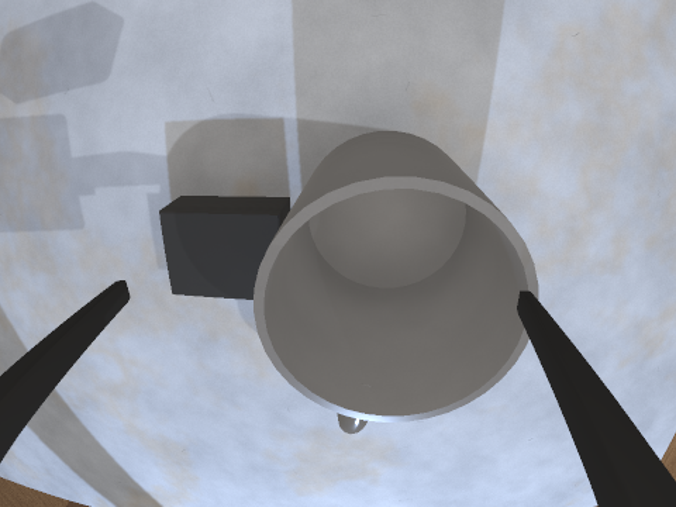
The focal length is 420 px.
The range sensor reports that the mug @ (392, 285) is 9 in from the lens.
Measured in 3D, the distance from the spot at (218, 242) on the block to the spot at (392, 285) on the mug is 4 in.
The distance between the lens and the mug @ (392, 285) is 9 in.
